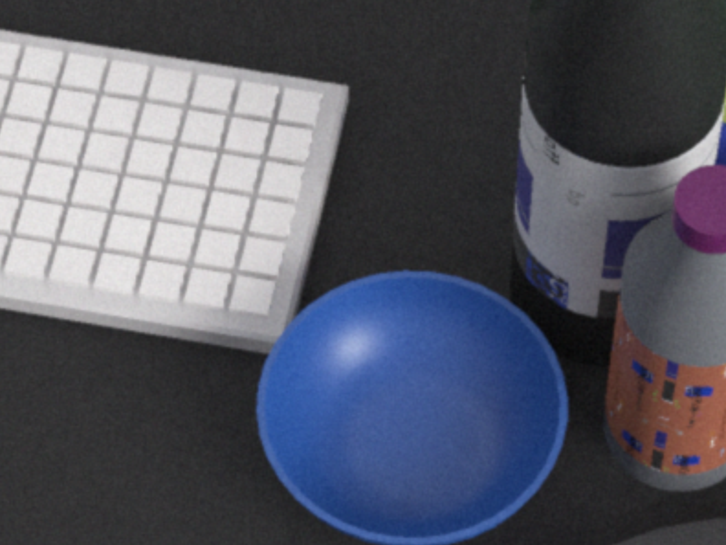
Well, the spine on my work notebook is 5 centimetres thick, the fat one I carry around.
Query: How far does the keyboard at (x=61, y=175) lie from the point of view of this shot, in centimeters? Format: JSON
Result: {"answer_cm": 128.6}
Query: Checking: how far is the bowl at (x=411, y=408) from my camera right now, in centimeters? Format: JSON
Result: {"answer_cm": 124.3}
